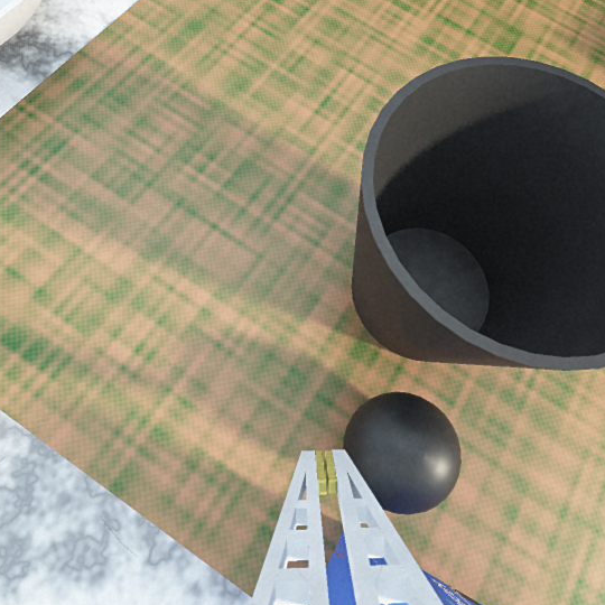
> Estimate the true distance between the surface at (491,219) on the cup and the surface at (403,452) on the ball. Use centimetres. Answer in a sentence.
The surface at (491,219) on the cup and the surface at (403,452) on the ball are 10.2 centimetres apart.
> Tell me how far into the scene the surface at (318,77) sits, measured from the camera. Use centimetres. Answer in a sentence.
The distance between the lens and the surface at (318,77) is 20.7 centimetres.
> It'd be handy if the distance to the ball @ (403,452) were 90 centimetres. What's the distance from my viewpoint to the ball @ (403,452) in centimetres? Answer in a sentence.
The camera sees the ball @ (403,452) at a depth of 11.8 centimetres.
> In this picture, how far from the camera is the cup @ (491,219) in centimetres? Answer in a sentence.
The distance between the lens and the cup @ (491,219) is 16.2 centimetres.
